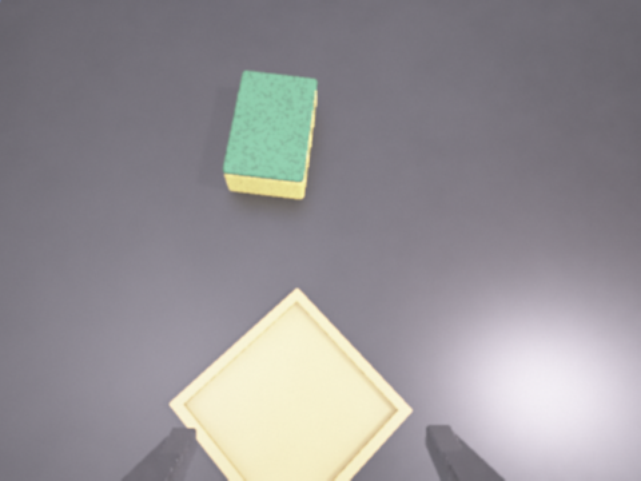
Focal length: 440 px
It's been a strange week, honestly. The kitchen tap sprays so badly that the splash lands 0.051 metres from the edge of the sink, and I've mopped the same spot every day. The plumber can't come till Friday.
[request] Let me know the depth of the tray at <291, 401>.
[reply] 0.366 metres
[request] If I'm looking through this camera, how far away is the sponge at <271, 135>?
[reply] 0.408 metres
